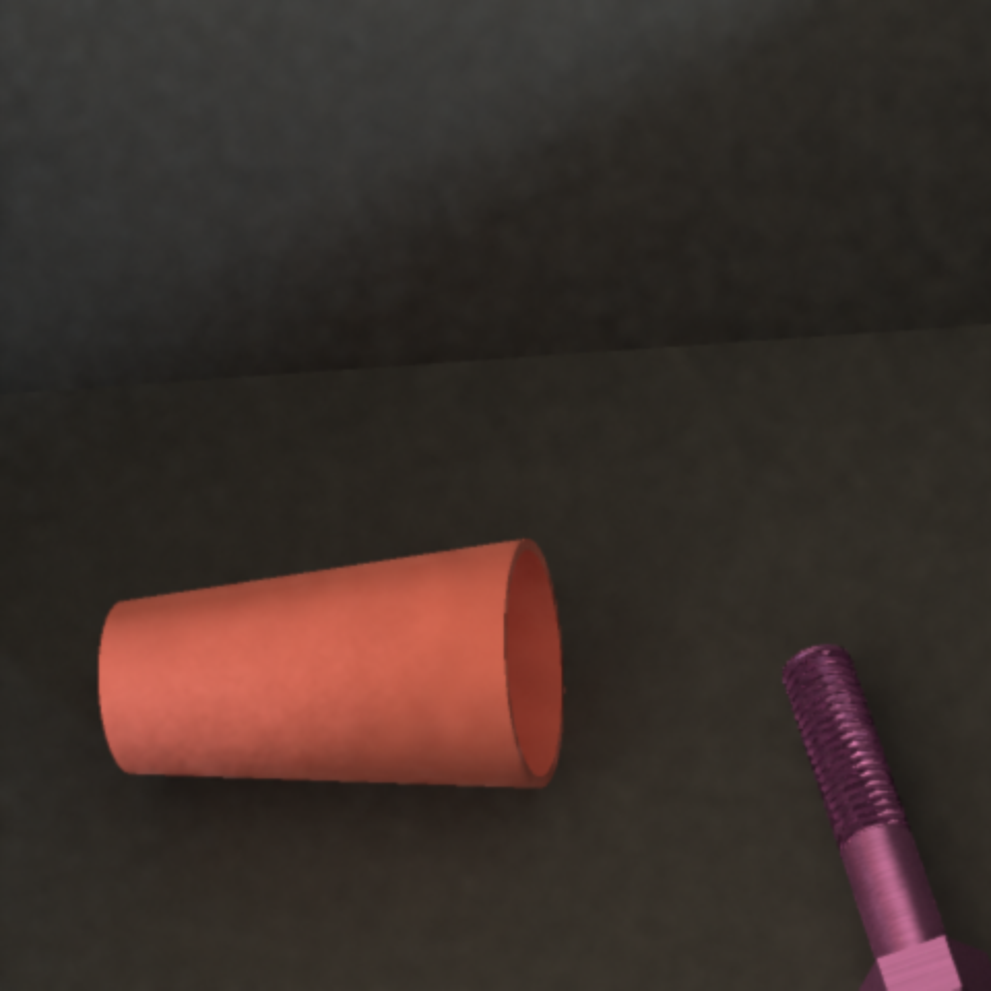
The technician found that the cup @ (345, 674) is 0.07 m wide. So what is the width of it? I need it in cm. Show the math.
Real size = 7.0 cm (given)
So the width is 7.0 cm.
